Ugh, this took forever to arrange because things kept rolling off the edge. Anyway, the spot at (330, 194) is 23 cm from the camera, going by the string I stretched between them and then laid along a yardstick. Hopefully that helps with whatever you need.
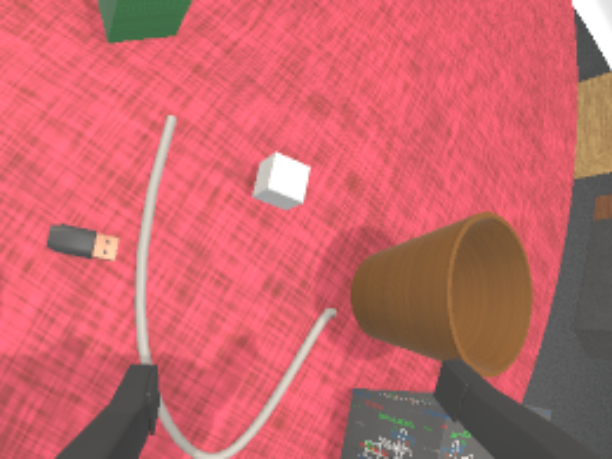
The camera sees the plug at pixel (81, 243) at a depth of 15.3 cm.
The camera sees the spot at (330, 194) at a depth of 23 cm.
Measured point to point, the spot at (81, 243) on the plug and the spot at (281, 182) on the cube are 9.2 cm apart.
